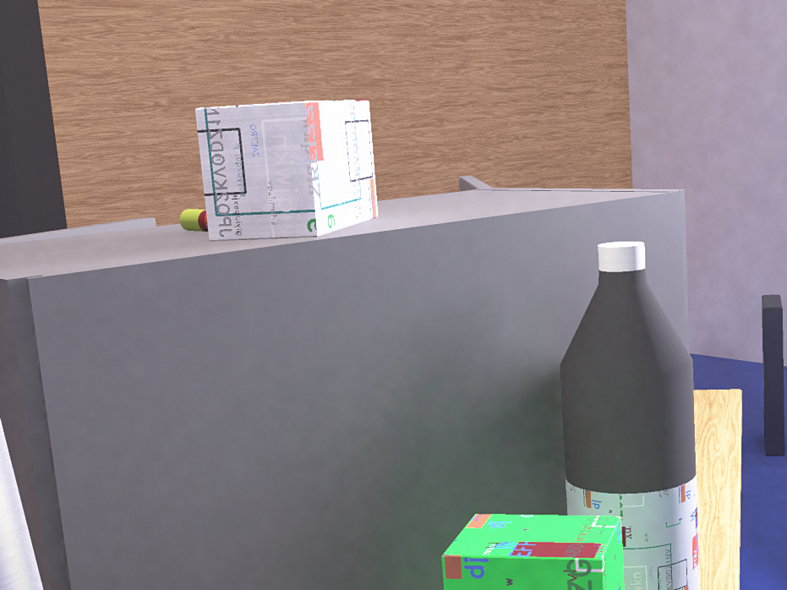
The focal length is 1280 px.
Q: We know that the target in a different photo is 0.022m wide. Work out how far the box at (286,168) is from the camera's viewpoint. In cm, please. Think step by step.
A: Physical size ~ 7.8 cm
Edge pixels: (282, 102), (291, 237)
Size in the image = sqrt((291 - 282)**2 + (237 - 102)**2) = 135 px
Distance = focal length * physical size / size in the image = 1280 * 7.8 / 135 = 74.0 cm
